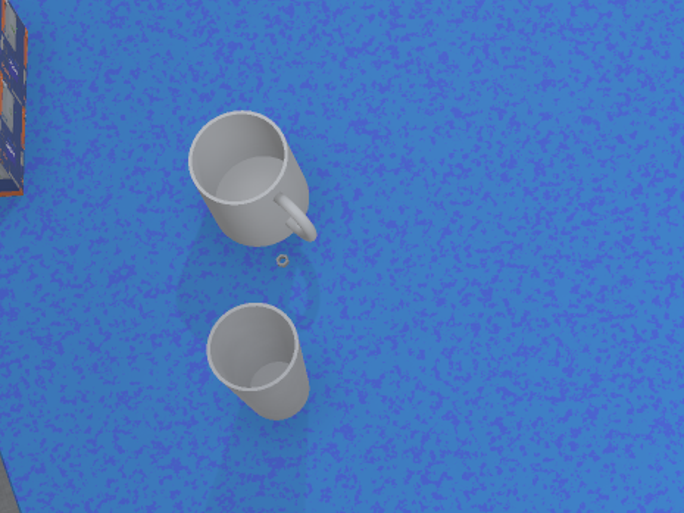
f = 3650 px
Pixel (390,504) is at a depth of 3.02 m.
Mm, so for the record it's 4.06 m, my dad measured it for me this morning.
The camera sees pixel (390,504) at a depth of 4.06 m.
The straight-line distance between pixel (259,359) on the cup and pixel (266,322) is 0.09 m.
